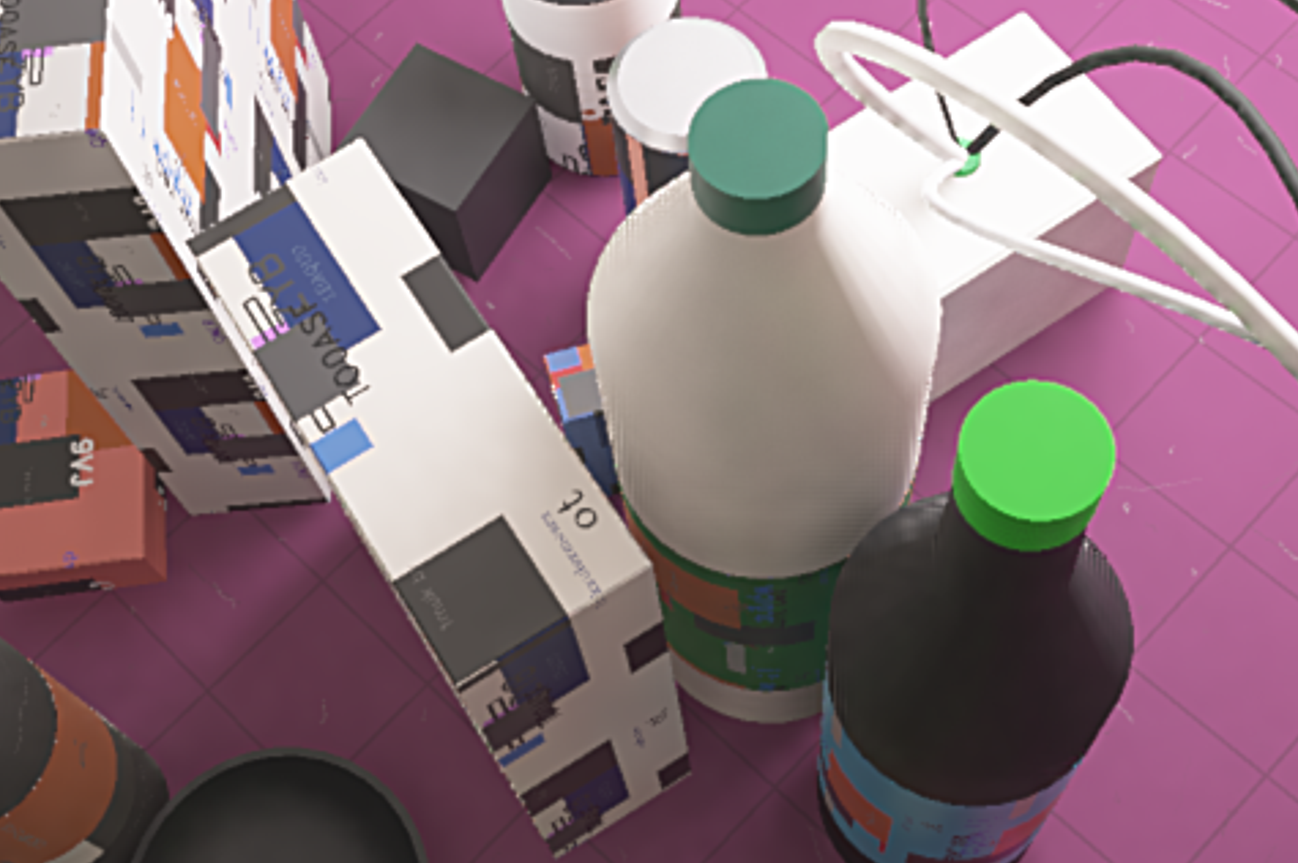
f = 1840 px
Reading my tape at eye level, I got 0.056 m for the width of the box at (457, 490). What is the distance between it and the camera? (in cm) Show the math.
Actual span ≈ 5.6 cm, as given
Opposite edges: (371, 549), (560, 434)
Span in the image = sqrt((560 - 371)^2 + (549 - 434)^2) = 221 px
Depth = focal length * actual span / span in the image = 1840 * 5.6 / 221 = 46.6 cm
